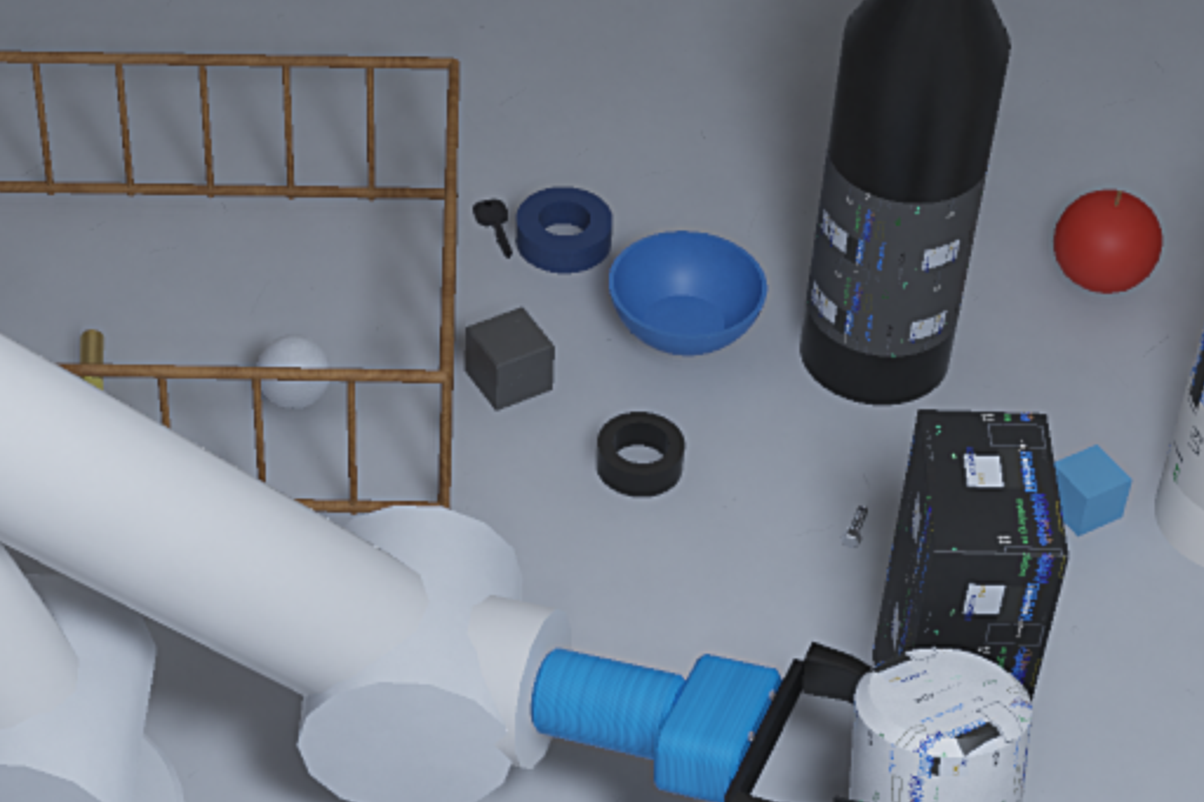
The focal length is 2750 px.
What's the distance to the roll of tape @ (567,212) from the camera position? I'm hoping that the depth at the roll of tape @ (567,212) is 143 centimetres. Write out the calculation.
Physical size ≈ 5.7 cm
Edges: (516, 229), (610, 229)
Apparent size = 610 − 516 = 94 px
Depth = focal length × physical size ÷ apparent size = 2750 × 5.7 ÷ 94 = 166.8 cm
